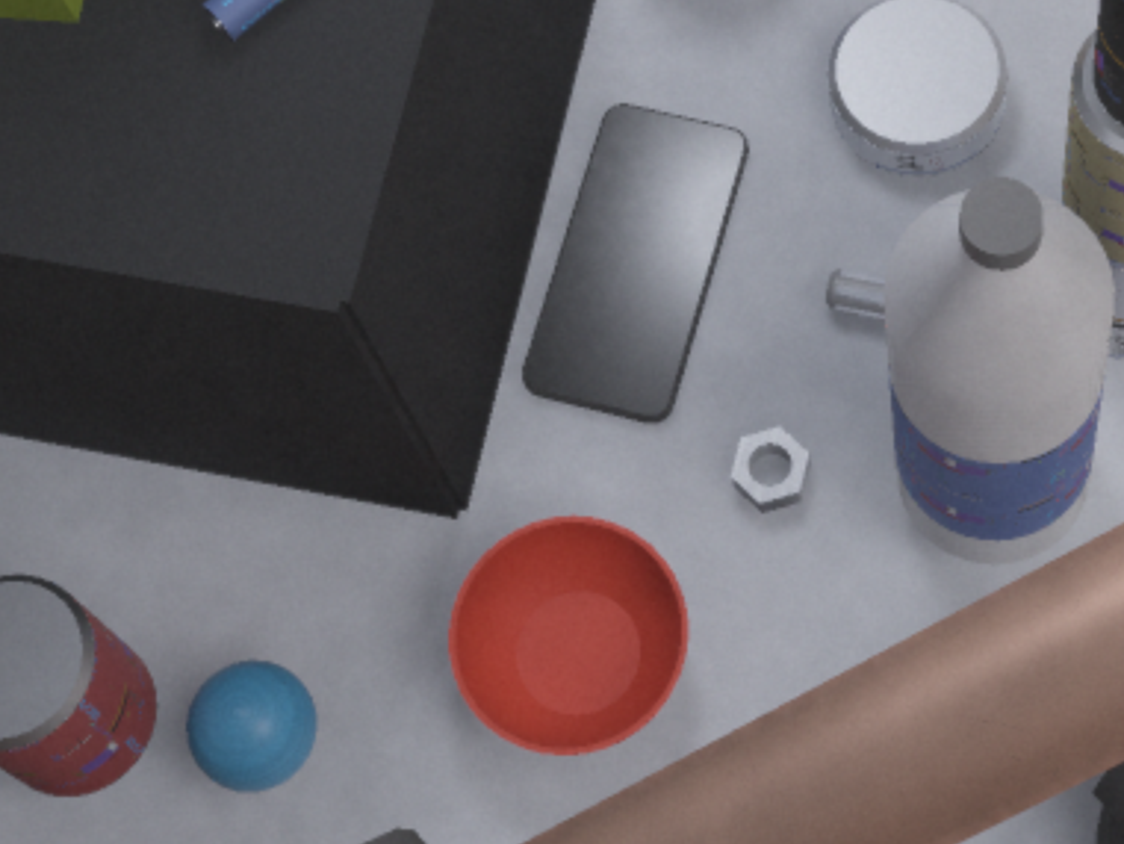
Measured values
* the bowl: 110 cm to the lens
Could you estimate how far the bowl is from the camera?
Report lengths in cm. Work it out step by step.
Depth = 110.0 cm (your figure)
So the depth is 110.0 cm.
